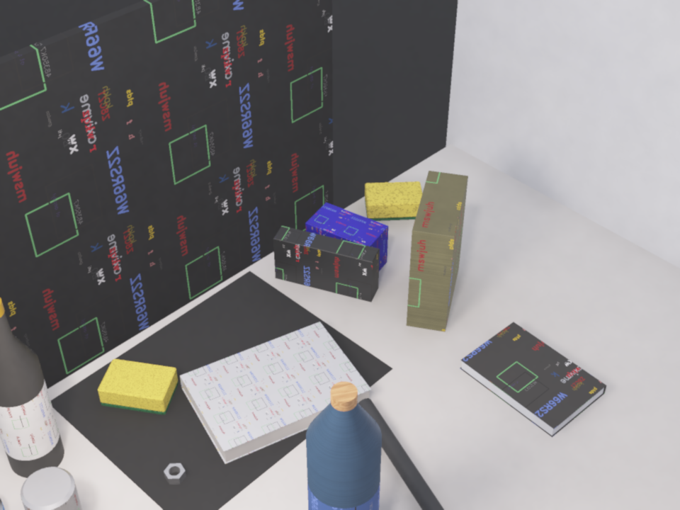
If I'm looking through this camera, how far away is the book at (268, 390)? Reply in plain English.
About 149.1 centimetres from the camera.

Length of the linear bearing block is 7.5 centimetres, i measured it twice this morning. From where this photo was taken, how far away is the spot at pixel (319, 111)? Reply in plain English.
The camera is 225.8 centimetres from the spot at pixel (319, 111).

